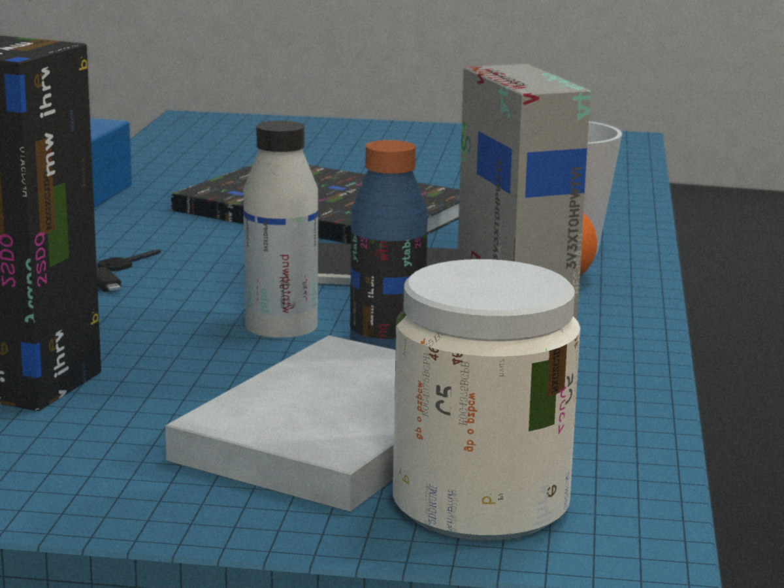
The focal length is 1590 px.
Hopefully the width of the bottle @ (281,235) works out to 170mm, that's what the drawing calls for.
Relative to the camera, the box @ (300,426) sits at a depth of 822mm.
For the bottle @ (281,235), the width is 46mm.
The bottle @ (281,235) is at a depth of 985mm.
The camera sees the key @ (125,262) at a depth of 1140mm.
